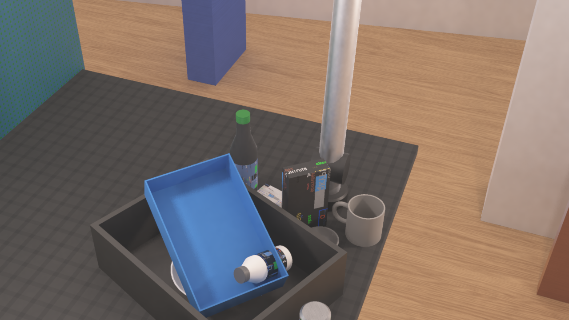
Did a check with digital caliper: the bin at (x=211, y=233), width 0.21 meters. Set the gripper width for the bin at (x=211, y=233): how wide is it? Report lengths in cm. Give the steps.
Physical size ≈ 21.0 cm (given)
No estimate is needed, so the answer is 21.0 cm.
